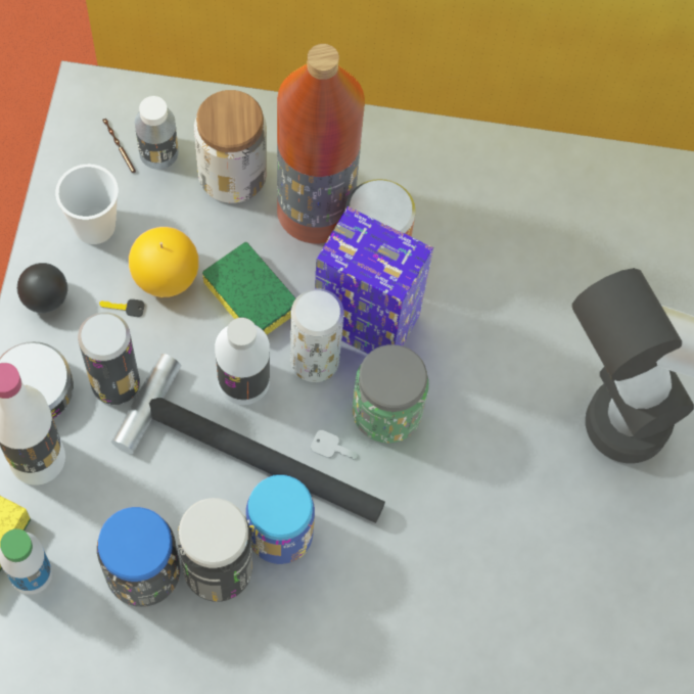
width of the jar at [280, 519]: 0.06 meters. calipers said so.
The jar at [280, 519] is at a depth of 1.44 meters.
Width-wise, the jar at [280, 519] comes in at 0.06 meters.
